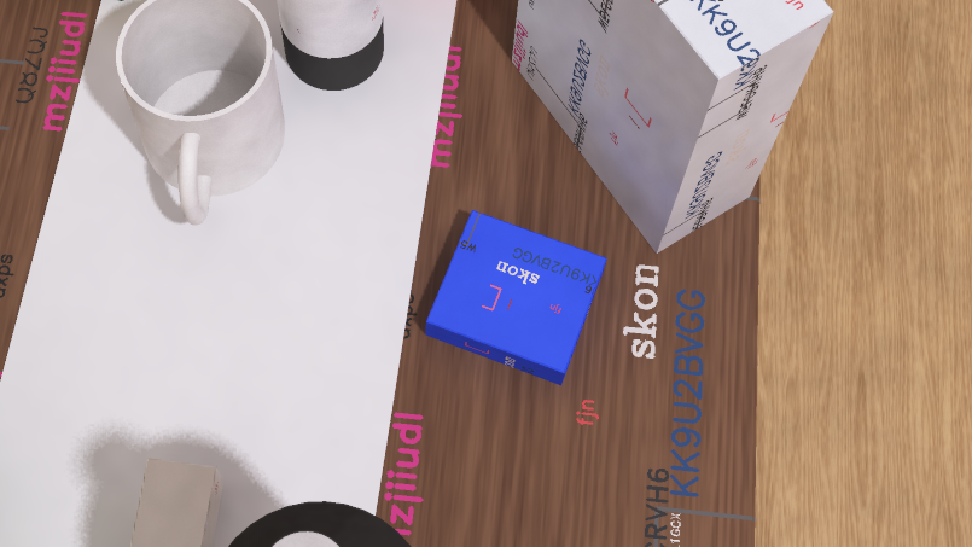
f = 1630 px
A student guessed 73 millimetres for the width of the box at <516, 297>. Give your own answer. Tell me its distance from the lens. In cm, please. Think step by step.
Actual span ≈ 7.9 cm
Opposite edges: (447, 271), (583, 321)
Span in pixels = √((583 − 447)² + (321 − 271)²) = 145 px
Distance = focal length × actual span ÷ span in pixels = 1630 × 7.9 ÷ 145 = 88.8 cm
